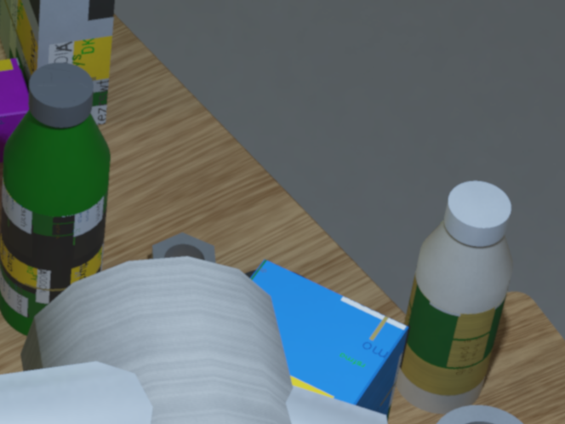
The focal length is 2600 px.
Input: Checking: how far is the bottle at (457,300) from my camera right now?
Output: 1.24 m
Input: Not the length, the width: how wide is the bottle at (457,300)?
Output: 0.04 m
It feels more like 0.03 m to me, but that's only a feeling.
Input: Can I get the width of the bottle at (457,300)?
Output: 0.04 m
